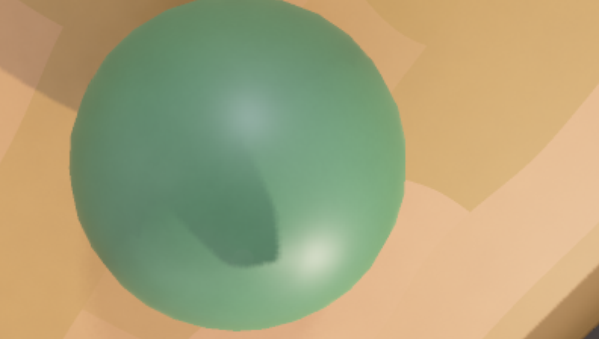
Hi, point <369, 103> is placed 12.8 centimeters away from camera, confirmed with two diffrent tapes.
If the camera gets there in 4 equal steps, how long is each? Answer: 3.2 centimeters.
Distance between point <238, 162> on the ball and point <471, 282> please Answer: Approx. 11.9 centimeters.
